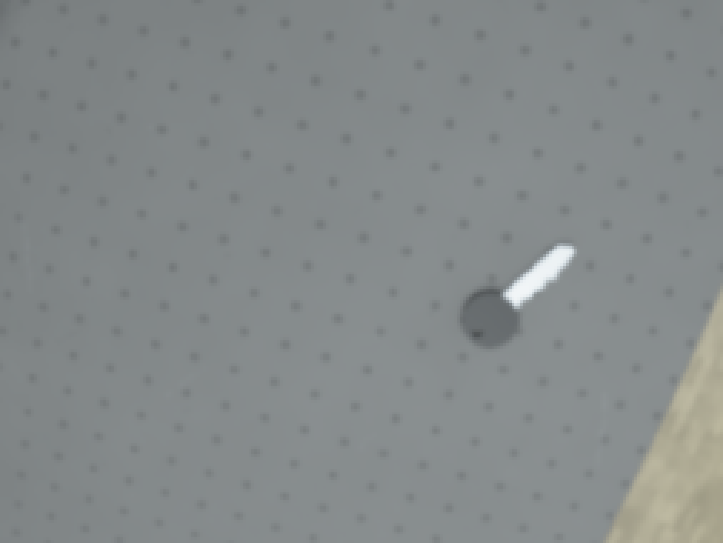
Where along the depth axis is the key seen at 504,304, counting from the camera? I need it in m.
0.31 m
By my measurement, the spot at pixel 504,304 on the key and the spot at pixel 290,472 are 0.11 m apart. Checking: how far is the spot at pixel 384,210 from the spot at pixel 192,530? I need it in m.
0.16 m
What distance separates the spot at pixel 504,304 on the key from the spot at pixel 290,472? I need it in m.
0.11 m
